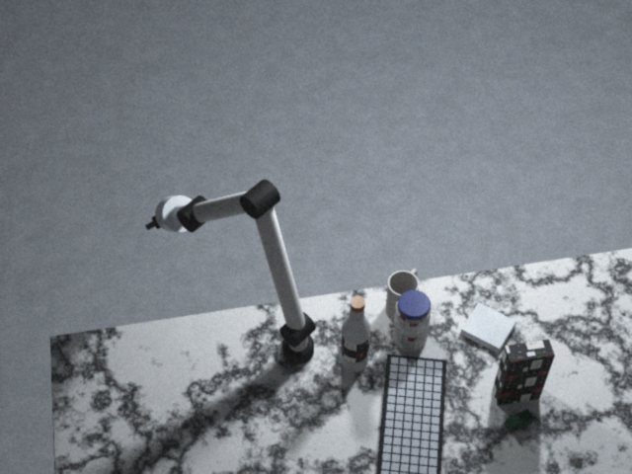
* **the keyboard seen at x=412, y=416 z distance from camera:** 2.2 m.
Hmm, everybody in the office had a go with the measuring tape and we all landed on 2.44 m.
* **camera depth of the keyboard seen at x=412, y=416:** 2.44 m.
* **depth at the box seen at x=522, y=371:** 2.36 m.
